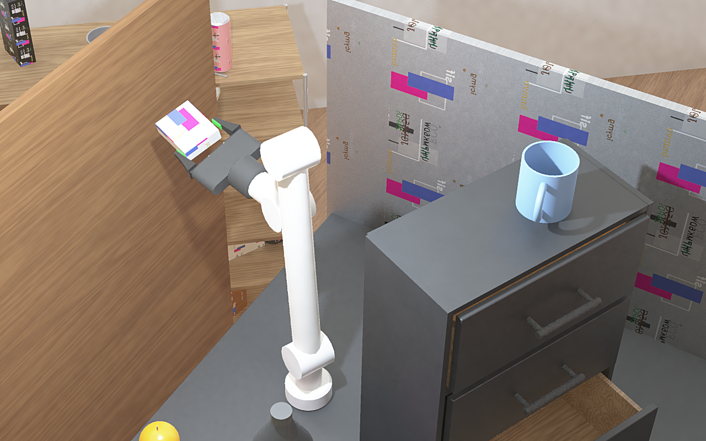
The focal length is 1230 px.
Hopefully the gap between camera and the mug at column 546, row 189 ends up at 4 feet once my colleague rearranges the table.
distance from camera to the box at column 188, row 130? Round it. Roughly 7 feet
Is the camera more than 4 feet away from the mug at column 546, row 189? Yep
